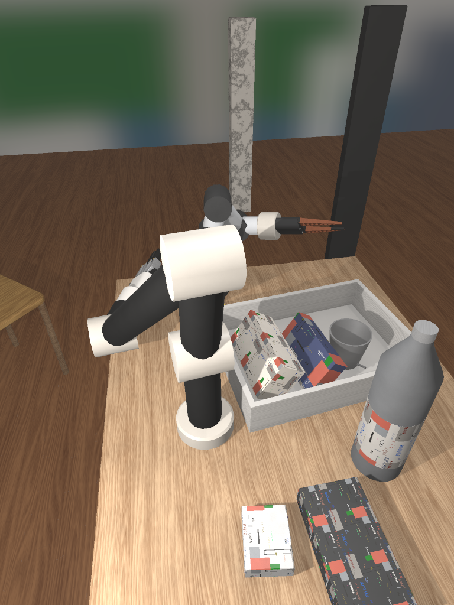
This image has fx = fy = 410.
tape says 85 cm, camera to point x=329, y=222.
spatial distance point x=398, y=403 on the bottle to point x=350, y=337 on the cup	29.7 cm
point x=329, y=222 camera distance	85 cm
